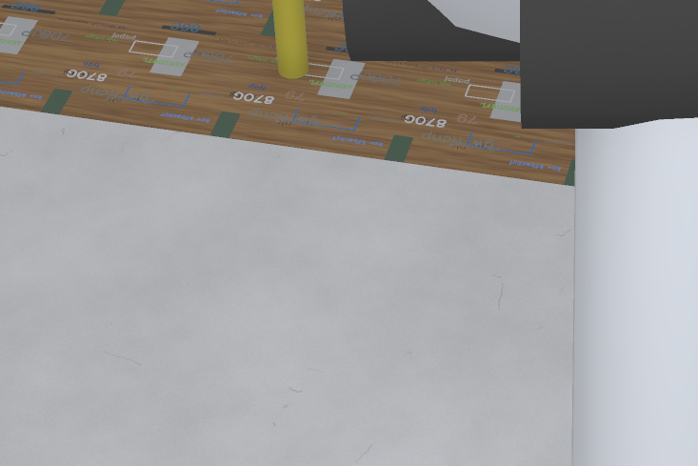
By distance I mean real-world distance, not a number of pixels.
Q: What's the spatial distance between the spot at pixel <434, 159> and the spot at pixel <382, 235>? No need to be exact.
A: 119 cm
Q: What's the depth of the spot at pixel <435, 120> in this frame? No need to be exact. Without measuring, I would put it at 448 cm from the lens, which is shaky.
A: 217 cm
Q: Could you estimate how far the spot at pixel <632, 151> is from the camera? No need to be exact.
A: 50 cm
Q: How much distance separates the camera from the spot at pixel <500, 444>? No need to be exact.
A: 86 cm
